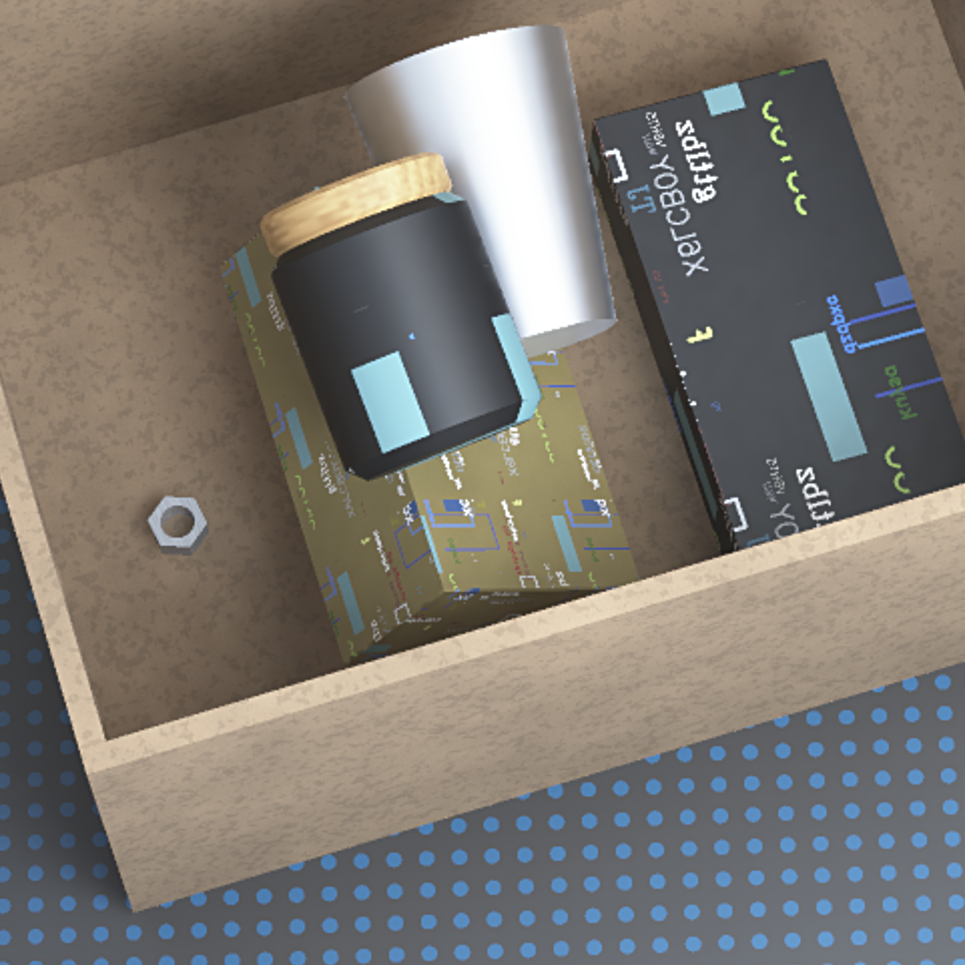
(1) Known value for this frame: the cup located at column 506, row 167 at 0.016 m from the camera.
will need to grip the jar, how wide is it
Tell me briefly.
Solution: Around 0.07 m across.
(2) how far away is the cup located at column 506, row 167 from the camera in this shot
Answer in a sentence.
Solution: 0.016 m can't be right. It looks like about 2.07 m.
